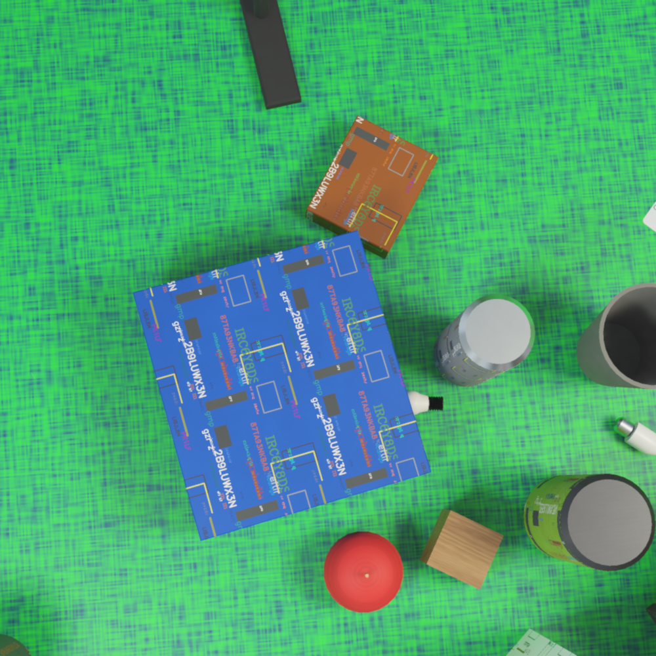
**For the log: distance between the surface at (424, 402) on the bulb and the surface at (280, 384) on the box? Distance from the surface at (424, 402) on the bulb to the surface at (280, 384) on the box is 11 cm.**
11 cm

